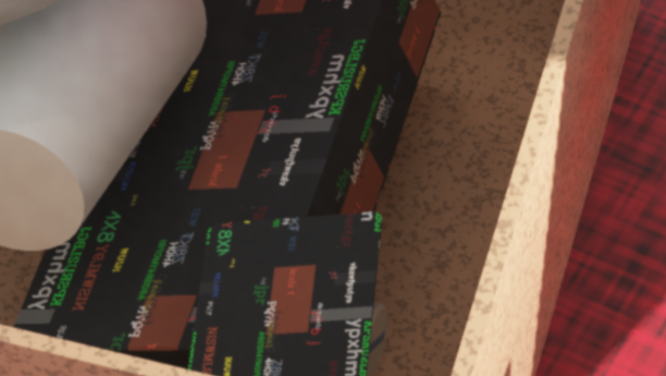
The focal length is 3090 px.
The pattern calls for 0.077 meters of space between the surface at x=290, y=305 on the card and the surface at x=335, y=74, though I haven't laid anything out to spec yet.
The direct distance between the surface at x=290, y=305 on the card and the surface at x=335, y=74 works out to 0.105 meters.
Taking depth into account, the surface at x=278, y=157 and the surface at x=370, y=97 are 0.04 meters apart.
